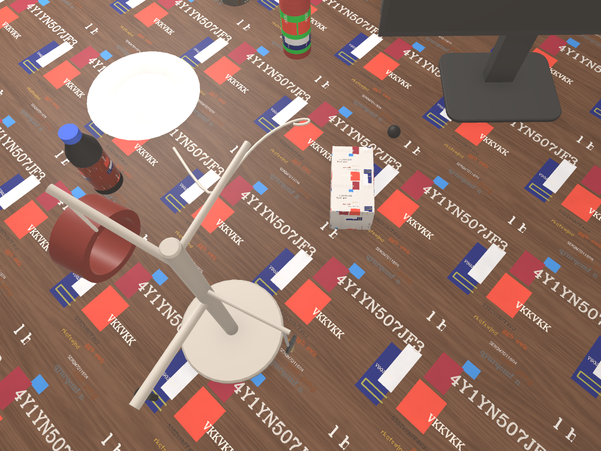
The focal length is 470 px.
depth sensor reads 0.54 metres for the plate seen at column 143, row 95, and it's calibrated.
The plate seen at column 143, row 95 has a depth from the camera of 0.54 metres.
